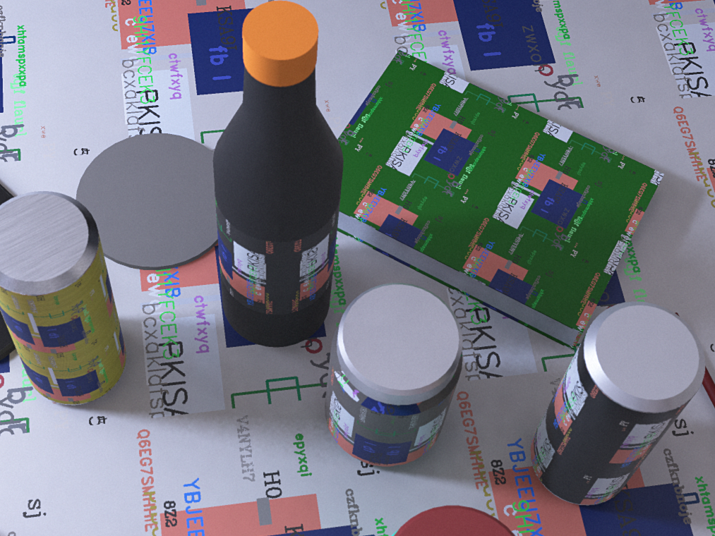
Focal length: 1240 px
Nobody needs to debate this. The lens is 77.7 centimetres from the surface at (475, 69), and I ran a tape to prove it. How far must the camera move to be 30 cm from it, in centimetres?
47.7 cm

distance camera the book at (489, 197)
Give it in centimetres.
70.5 cm

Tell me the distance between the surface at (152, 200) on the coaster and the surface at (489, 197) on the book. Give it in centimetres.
19.2 cm

